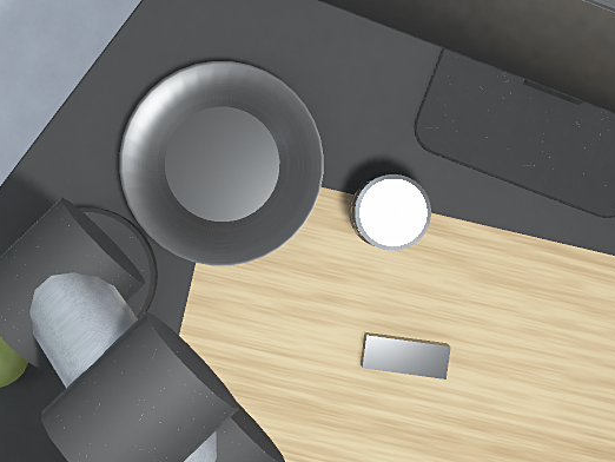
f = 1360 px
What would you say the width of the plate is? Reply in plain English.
In reality, the plate is 18.9 cm wide.
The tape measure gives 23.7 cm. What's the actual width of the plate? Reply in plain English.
The physical width of the plate comes out to 23.7 cm.
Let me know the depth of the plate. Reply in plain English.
The plate sits 162.1 cm from the camera.
